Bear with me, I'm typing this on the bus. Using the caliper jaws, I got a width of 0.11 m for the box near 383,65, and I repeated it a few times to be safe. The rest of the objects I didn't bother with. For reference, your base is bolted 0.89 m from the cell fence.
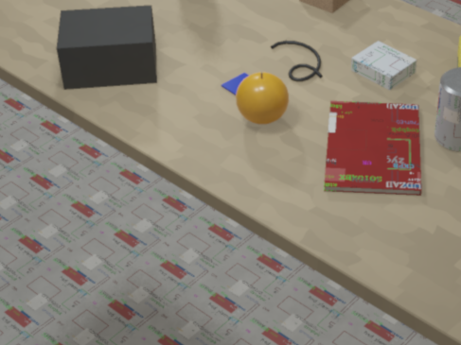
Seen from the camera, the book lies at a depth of 1.81 m.
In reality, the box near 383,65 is 0.11 m wide.
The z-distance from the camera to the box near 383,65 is 1.98 m.
